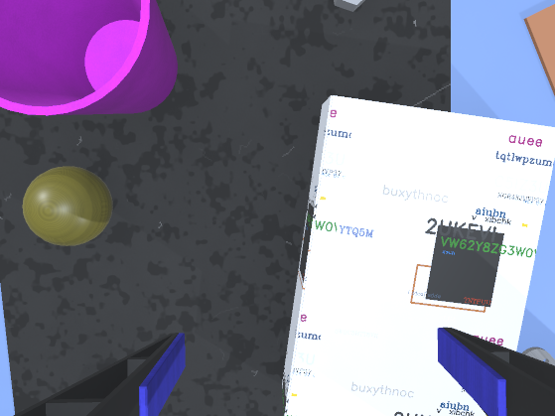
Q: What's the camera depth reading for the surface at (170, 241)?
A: The distance from the camera to the surface at (170, 241) is 24.1 centimetres.
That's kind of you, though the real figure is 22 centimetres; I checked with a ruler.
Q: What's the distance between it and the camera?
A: The range from the camera to the surface at (170, 241) is 22 centimetres.
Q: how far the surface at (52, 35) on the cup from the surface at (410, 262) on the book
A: In the real scene, the surface at (52, 35) on the cup and the surface at (410, 262) on the book are separated by 19.3 centimetres, point to point.
